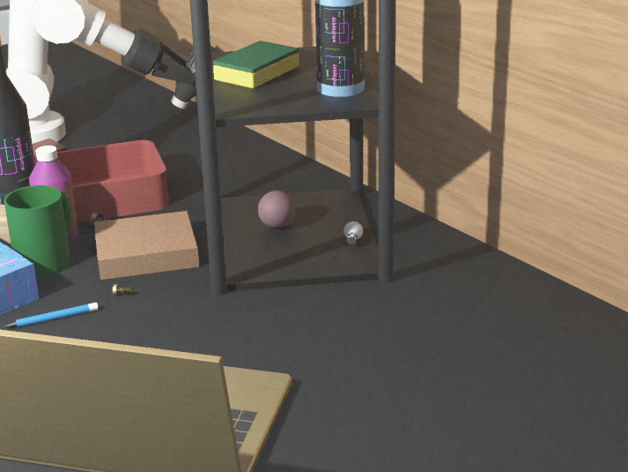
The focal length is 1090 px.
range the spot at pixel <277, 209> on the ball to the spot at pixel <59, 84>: 873 mm
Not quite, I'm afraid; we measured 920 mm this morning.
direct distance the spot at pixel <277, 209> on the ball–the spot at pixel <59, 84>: 920 mm
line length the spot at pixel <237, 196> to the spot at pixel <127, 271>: 310 mm
